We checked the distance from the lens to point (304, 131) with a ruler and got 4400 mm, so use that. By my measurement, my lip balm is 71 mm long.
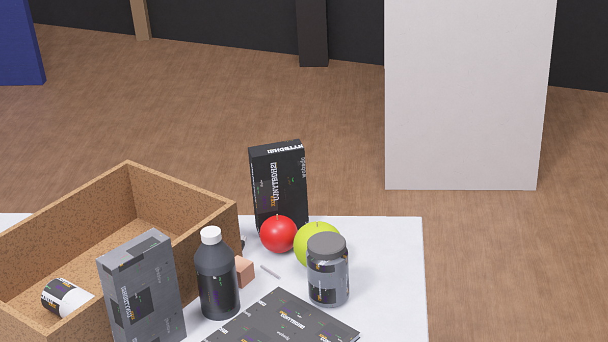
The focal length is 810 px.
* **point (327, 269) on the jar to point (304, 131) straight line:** 2868 mm
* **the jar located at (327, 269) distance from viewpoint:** 1562 mm
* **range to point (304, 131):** 4400 mm
